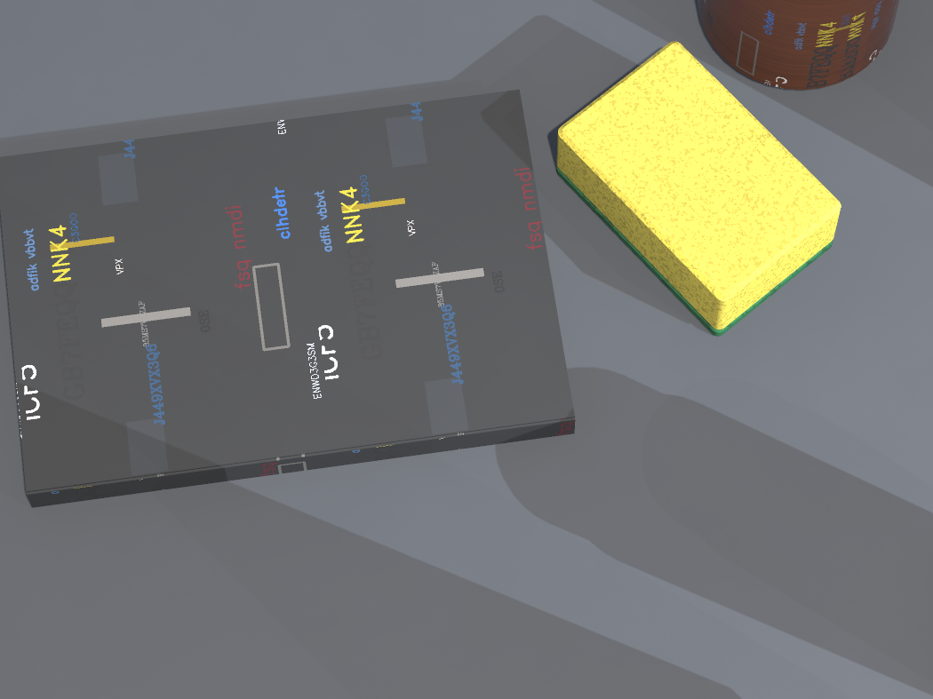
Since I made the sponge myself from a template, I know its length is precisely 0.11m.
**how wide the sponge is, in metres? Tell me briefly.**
0.08m

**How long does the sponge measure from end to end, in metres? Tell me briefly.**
That's given as 0.11m.

